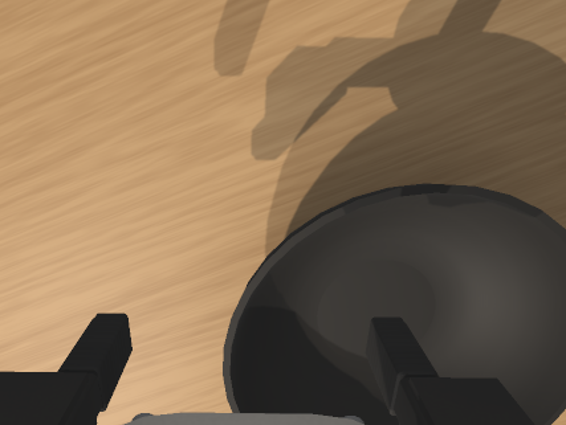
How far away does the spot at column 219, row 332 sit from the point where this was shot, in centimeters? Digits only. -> 19.8
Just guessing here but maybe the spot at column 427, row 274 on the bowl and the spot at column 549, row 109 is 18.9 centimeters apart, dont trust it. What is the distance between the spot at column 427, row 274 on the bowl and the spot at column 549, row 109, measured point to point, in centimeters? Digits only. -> 8.6
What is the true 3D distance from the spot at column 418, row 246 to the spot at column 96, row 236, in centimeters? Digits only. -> 15.1
